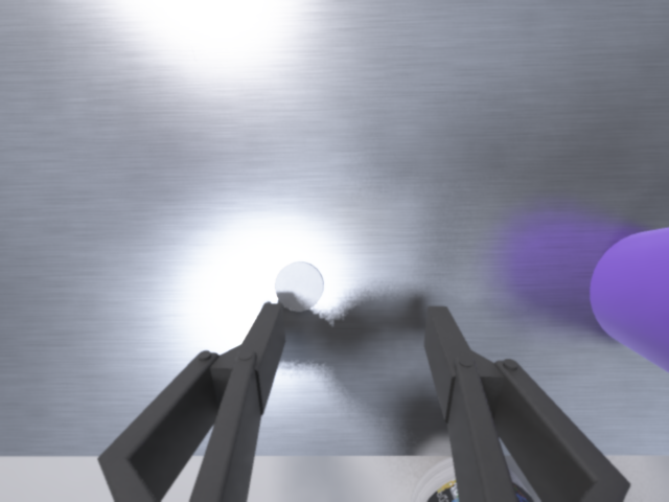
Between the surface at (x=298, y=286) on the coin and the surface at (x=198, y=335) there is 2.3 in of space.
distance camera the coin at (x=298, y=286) 6.9 in
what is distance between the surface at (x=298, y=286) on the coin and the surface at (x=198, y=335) 2.3 in
